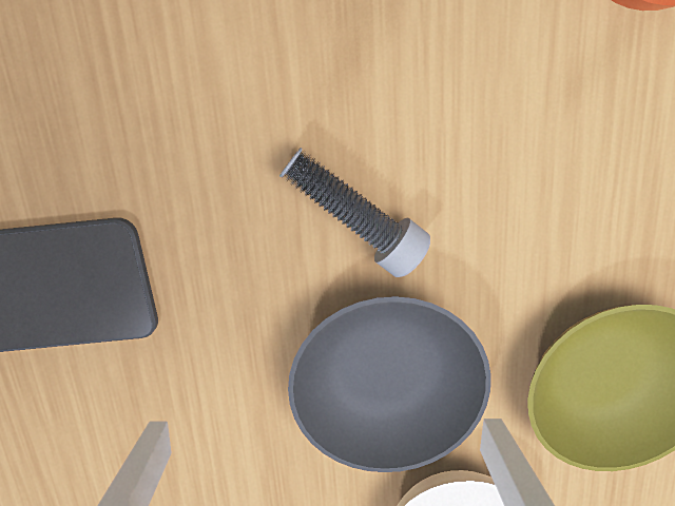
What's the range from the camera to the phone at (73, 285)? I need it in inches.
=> about 11.3 inches
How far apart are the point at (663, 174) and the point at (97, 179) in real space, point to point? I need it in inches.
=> about 12.7 inches
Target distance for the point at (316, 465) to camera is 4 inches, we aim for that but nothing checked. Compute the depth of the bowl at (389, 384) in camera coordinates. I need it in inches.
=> about 12.5 inches
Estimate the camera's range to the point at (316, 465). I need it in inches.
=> about 13.4 inches
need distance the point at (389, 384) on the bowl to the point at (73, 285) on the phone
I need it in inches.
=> about 8 inches
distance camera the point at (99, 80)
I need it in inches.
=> about 10.2 inches
